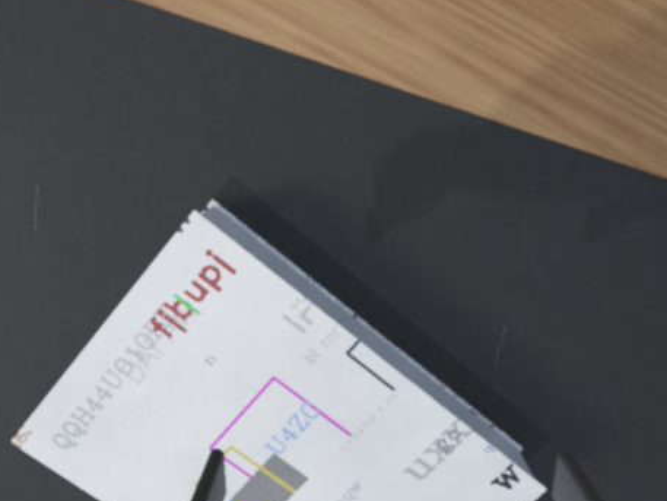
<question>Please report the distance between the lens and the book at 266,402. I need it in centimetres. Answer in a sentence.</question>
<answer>I'd estimate 19.4 cm.</answer>
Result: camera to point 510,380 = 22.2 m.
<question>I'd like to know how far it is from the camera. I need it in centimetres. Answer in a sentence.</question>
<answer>Roughly 22.2 cm. The 22.2 m figure must have the wrong number or unit.</answer>
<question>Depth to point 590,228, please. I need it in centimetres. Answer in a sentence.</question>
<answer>The depth is 20.4 cm.</answer>
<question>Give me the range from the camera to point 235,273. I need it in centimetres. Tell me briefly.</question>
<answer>Somewhere near 18.1 cm.</answer>
